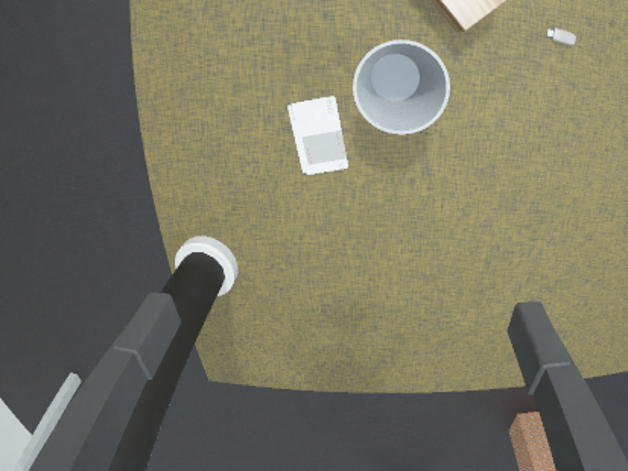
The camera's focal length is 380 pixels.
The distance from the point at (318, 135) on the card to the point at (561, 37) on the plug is 30.1 centimetres.
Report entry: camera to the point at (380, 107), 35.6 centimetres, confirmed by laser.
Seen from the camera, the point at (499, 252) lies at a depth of 46.3 centimetres.
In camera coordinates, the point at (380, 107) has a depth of 35.6 centimetres.
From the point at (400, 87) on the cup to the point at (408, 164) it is 9.1 centimetres.
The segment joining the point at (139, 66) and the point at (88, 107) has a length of 131.9 centimetres.
